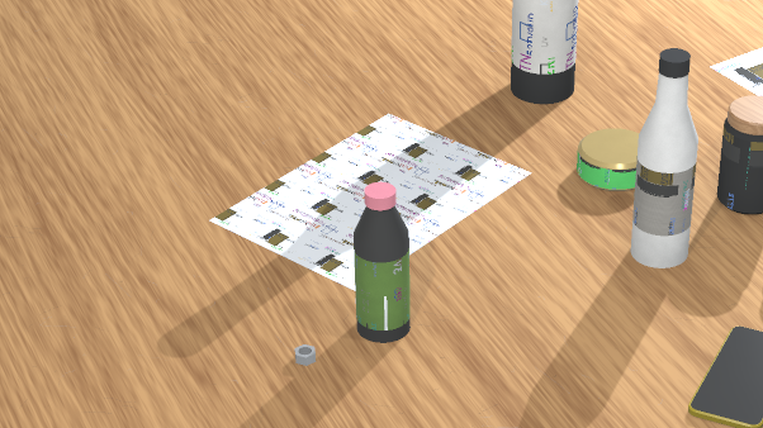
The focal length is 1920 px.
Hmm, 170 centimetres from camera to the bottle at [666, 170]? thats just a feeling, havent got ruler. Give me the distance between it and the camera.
192 centimetres

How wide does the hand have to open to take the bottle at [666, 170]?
6 centimetres

